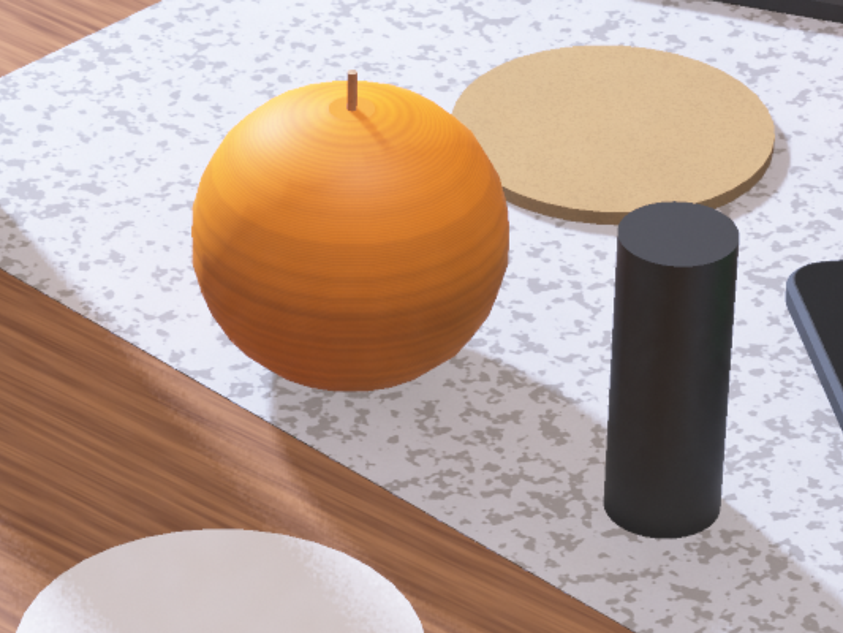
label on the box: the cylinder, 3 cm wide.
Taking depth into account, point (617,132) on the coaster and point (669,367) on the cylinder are 20.2 cm apart.
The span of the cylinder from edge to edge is 3 cm.
